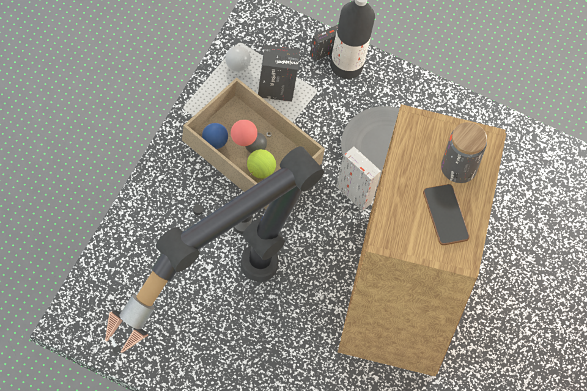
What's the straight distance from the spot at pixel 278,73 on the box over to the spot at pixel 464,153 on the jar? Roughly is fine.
Approximately 0.8 m.
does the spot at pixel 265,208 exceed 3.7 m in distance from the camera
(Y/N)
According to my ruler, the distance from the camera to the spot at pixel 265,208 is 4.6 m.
Y.
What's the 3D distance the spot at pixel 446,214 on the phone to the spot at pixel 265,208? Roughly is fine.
Approximately 0.7 m.
